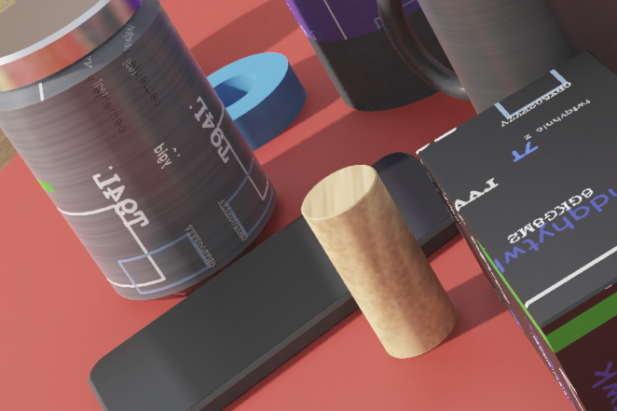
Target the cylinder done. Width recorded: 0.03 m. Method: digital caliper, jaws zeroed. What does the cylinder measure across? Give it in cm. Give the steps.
Actual span ≈ 3.0 cm (your figure)
Answer: 3.0 cm
